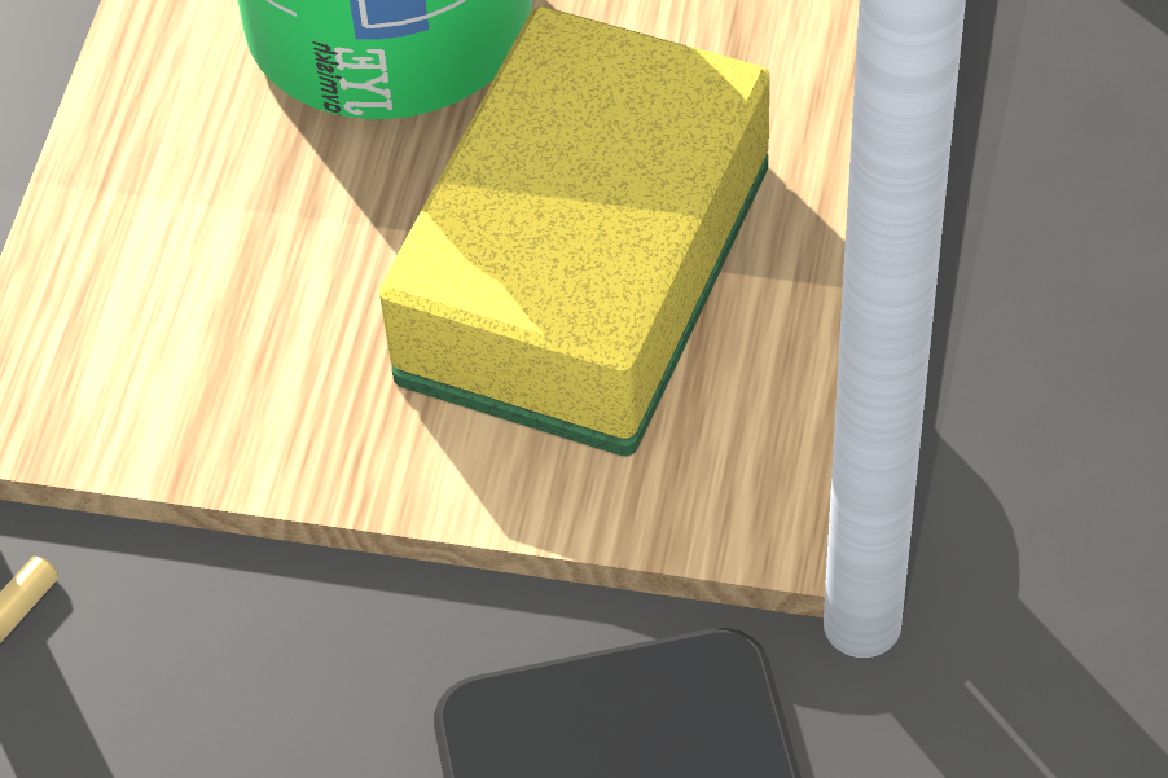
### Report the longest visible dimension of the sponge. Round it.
Roughly 0.09 m at its longest.

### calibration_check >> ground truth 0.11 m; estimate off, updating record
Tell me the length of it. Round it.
The stated value is 0.11 m.

